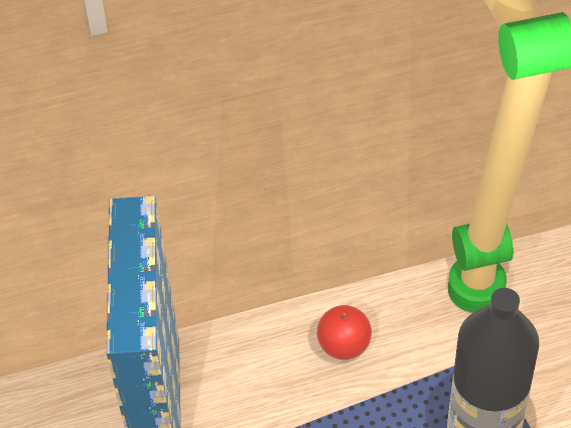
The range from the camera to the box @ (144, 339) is 1.47 m.
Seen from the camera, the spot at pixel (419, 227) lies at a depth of 2.99 m.
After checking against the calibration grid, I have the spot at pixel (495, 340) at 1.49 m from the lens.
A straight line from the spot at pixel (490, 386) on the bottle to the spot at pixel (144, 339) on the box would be 0.38 m long.
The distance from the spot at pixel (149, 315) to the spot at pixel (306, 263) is 1.47 m.
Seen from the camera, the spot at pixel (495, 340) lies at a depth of 1.49 m.
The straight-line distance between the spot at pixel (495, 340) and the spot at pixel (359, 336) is 0.3 m.
